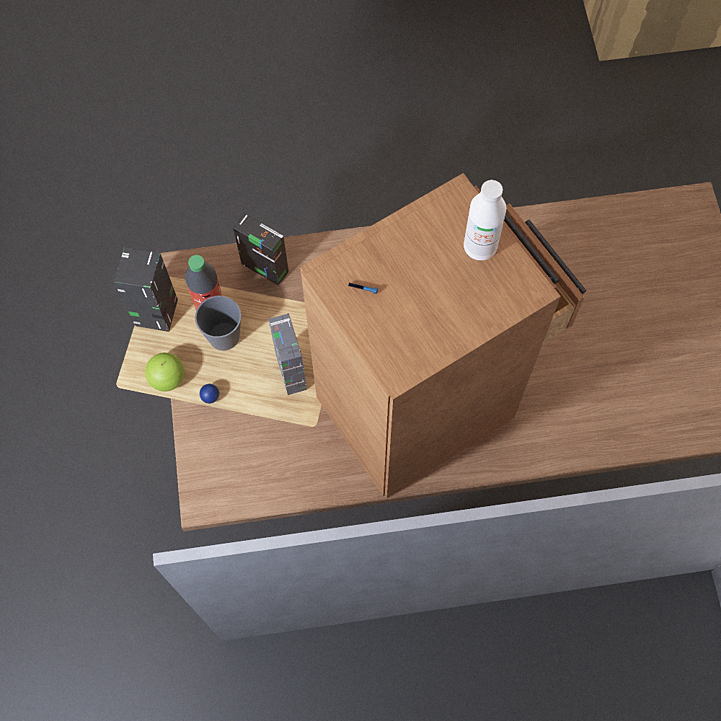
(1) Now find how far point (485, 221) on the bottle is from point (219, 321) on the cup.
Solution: 0.84 m
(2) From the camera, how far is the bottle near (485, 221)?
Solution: 1.58 m
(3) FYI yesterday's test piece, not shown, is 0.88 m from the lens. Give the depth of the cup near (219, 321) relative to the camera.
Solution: 2.26 m
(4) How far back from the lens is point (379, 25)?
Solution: 3.31 m
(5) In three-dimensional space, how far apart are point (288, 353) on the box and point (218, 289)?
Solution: 0.25 m
